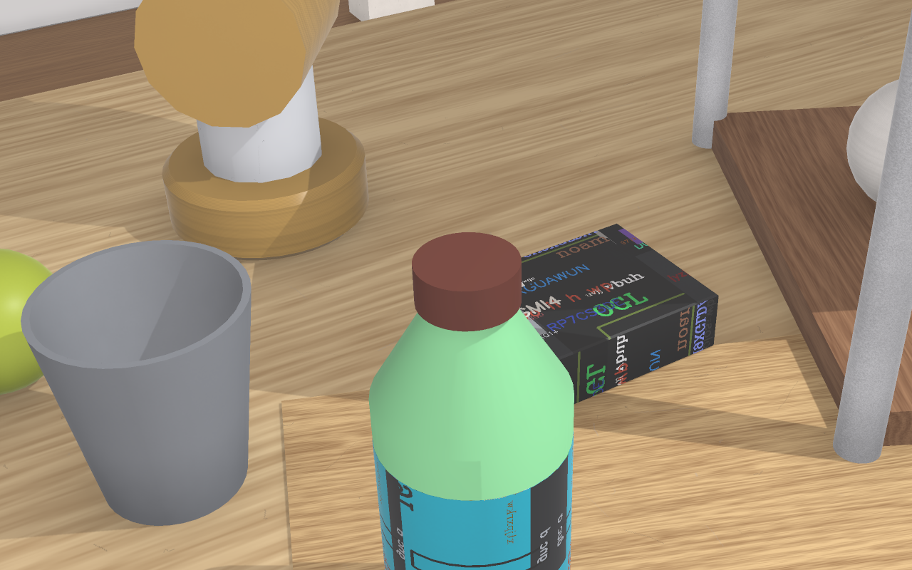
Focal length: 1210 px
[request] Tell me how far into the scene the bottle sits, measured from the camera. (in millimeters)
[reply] About 331 mm
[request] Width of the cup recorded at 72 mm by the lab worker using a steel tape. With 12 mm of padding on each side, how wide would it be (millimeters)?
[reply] 96 mm
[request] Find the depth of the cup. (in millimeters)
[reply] About 420 mm
